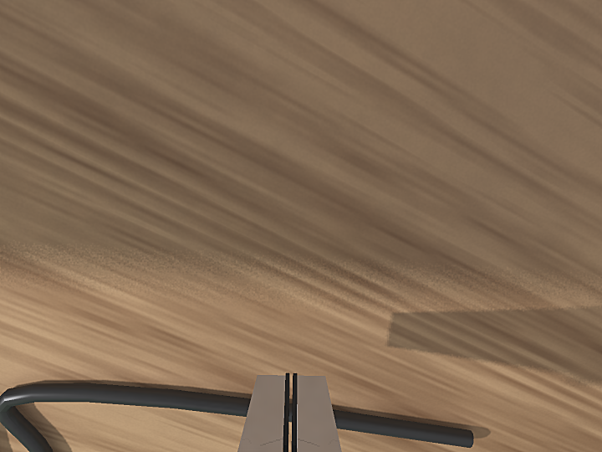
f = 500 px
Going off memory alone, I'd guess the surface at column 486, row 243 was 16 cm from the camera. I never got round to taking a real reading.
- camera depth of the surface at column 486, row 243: 13 cm
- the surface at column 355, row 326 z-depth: 14 cm
